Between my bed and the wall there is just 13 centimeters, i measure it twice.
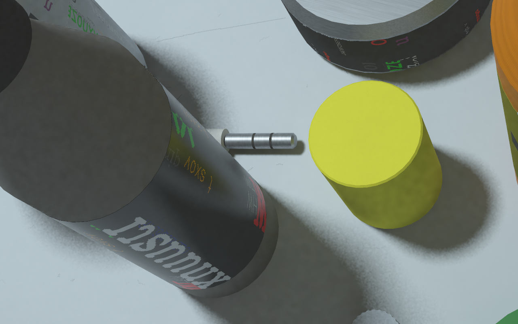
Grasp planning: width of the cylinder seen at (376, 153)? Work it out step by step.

Depth ≈ 27.4 cm
Edge pixels: (324, 176), (428, 135)
Span in pixels = √((428 − 324)² + (176 − 135)²) = 112 px
Focal length ≈ 830 px
Actual span = depth × span in pixels / focal length = 27.4 × 112 / 830 = 3.7 cm
